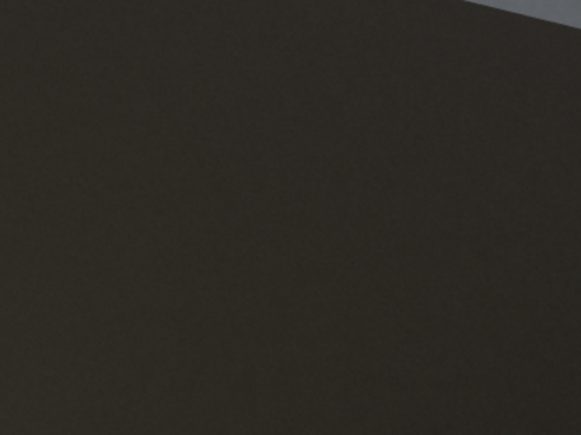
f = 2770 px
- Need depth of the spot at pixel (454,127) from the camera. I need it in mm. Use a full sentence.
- Relative to the camera, the spot at pixel (454,127) sits at a depth of 438 mm.
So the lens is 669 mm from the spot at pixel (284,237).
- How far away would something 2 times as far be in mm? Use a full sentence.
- It works out to 1338 mm.
